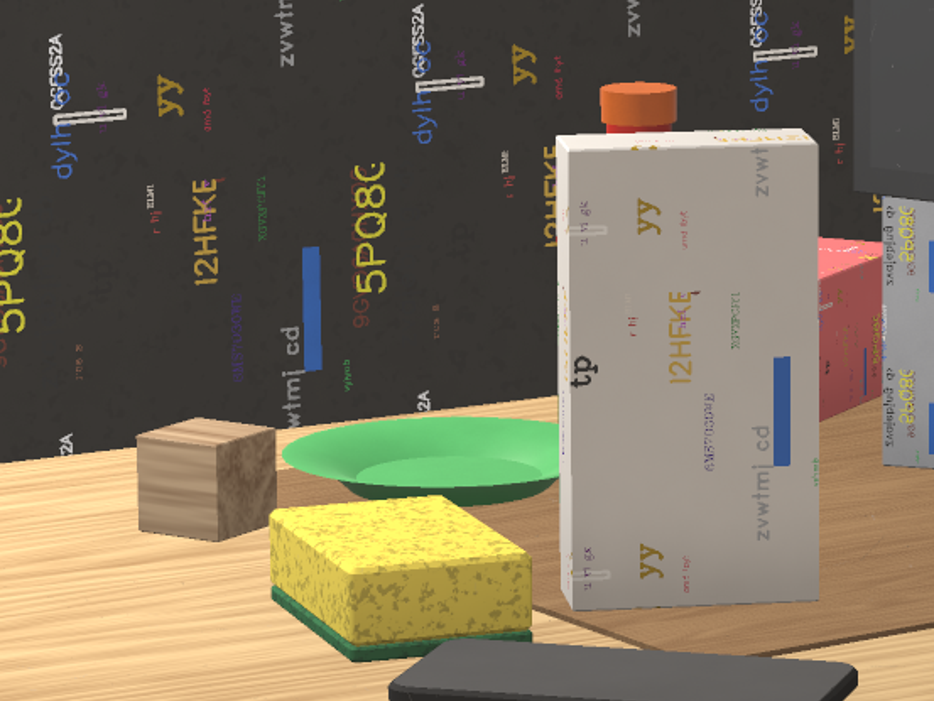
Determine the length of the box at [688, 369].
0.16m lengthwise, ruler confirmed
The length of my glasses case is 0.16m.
0.16m end to end.
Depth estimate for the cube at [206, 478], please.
The camera is 2.08m from the cube at [206, 478].
